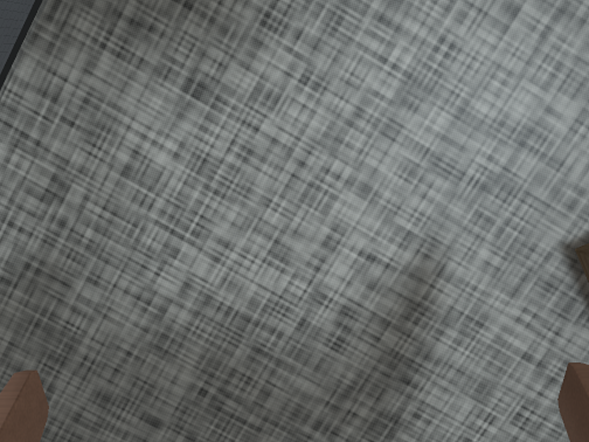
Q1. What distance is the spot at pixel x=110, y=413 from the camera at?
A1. 0.198 meters

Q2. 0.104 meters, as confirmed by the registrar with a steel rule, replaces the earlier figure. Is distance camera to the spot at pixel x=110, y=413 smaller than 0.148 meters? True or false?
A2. true

